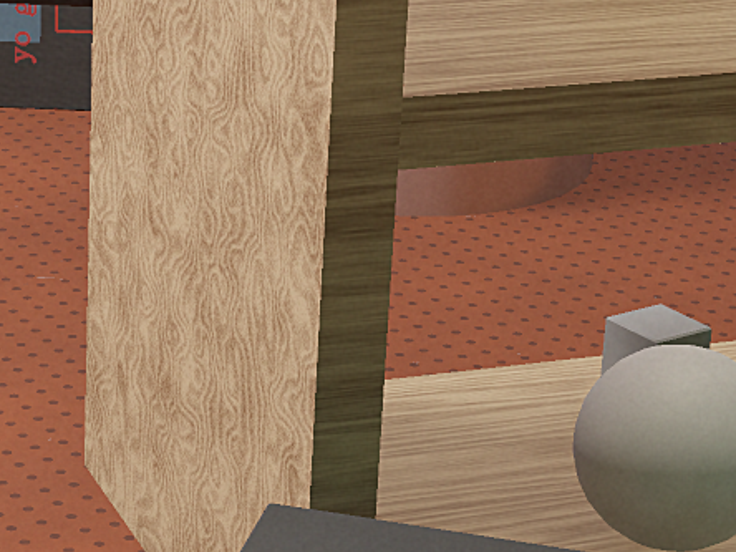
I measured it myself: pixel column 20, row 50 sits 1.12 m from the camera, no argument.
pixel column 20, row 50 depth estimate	1.12 m
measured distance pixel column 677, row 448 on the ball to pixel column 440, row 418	0.12 m
